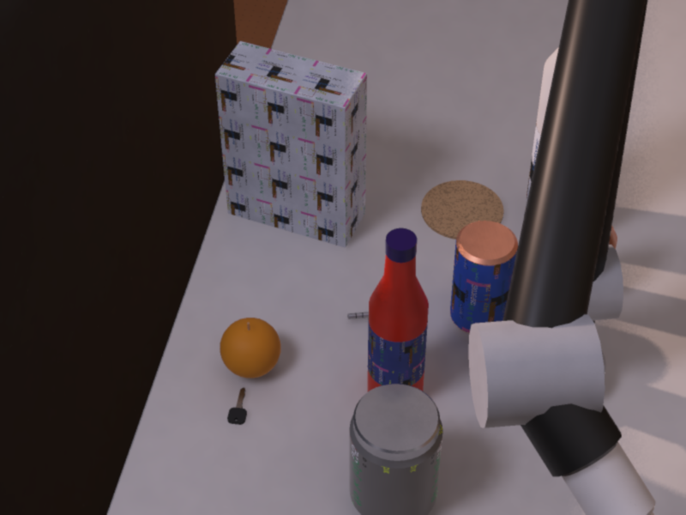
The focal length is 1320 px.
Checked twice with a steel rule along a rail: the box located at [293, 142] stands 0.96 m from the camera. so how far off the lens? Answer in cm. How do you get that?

Depth ≈ 96.0 cm, as given
So the depth is 96.0 cm.
